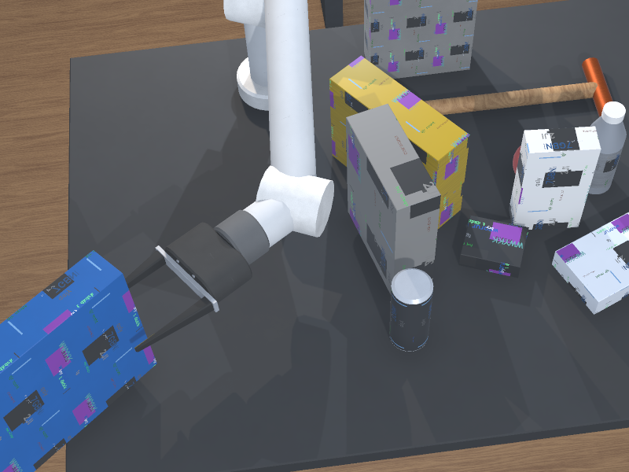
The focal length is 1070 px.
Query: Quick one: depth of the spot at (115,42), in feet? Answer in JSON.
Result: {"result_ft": 9.8}
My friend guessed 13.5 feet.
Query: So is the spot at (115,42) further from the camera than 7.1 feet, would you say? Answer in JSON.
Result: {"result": true}
